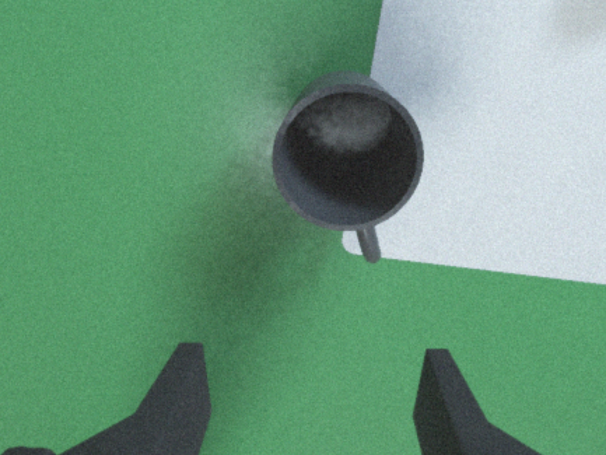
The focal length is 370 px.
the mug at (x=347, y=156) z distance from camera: 230 millimetres
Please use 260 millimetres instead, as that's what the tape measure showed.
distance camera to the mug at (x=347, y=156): 260 millimetres
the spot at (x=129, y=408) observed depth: 409 millimetres
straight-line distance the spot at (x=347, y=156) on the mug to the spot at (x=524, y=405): 327 millimetres
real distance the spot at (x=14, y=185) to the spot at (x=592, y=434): 602 millimetres
